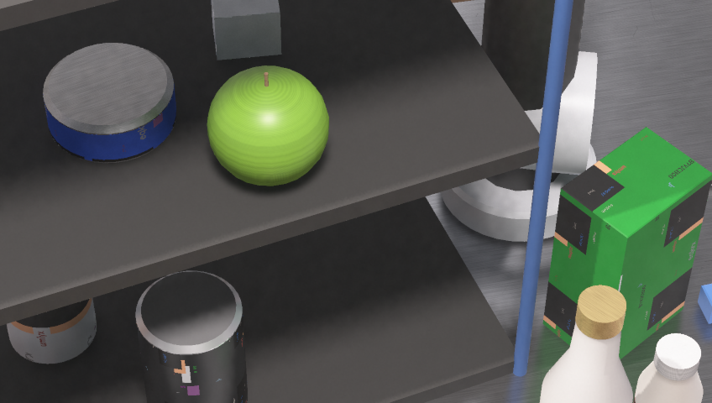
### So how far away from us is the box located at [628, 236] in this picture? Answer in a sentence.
Seen from the camera, the box located at [628, 236] lies at a depth of 126.8 centimetres.

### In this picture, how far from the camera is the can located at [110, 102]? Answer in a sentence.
In camera coordinates, the can located at [110, 102] has a depth of 117.6 centimetres.

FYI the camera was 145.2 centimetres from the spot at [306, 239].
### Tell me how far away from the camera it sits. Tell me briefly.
The depth of the spot at [306, 239] is 145.2 centimetres.

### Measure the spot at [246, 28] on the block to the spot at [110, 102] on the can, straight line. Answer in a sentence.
In the real scene, the spot at [246, 28] on the block and the spot at [110, 102] on the can are separated by 11.6 centimetres, point to point.

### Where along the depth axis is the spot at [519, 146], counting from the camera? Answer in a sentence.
The distance from the camera to the spot at [519, 146] is 120 centimetres.

